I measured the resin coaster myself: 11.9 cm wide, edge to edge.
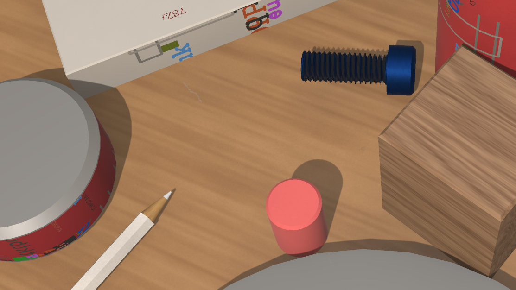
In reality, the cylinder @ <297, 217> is 2.4 cm wide.
